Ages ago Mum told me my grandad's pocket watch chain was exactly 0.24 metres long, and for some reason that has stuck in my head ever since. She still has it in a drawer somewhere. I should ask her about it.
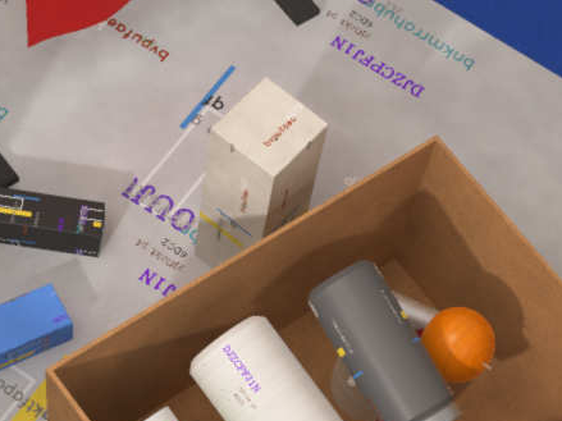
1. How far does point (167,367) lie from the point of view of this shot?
Approx. 1.51 metres.
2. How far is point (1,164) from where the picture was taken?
Approx. 1.67 metres.
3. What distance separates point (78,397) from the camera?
Approx. 1.42 metres.
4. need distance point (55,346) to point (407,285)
Approx. 0.34 metres.
